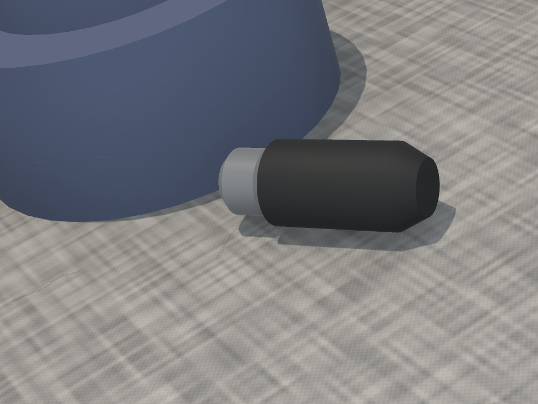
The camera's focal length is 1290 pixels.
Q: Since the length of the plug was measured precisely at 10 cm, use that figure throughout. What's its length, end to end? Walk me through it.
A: Real span ~ 10.0 cm (from the question)
Answer: 10.0 cm
